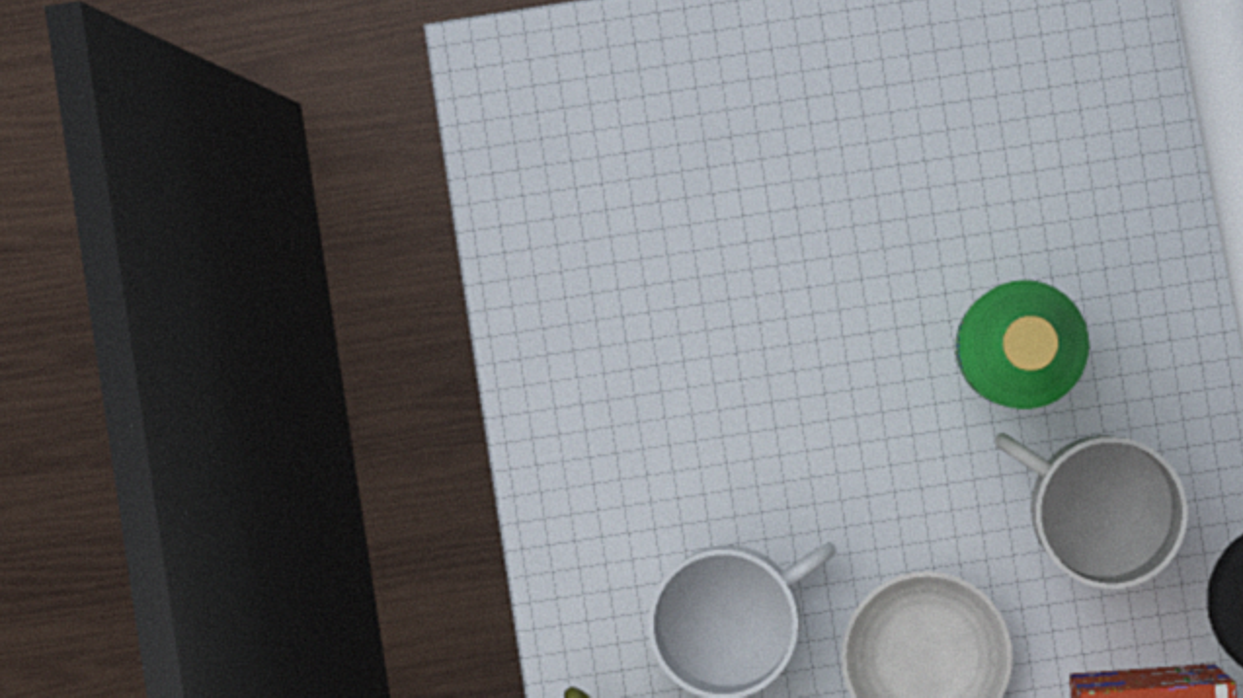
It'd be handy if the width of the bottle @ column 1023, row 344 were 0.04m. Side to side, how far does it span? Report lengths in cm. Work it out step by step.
Distance ≈ 266.5 cm
Edge pixels: (976, 392), (1069, 298)
Apparent size = √((1069 − 976)² + (392 − 298)²) = 132 px
Focal length ≈ 4580 px
Real size = distance × apparent size ÷ focal length = 266.5 × 132 ÷ 4580 = 7.7 cm
